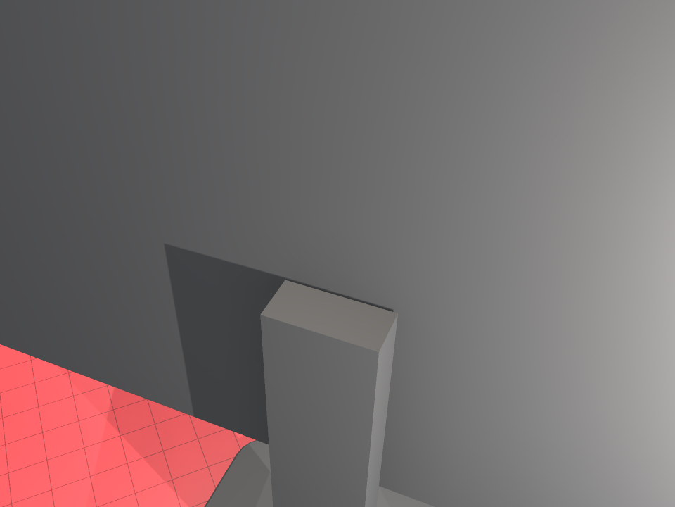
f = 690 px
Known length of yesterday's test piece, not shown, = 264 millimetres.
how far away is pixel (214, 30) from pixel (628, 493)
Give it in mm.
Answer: 271 millimetres
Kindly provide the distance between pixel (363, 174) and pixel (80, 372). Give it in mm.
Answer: 276 millimetres
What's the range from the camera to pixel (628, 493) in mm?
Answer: 317 millimetres
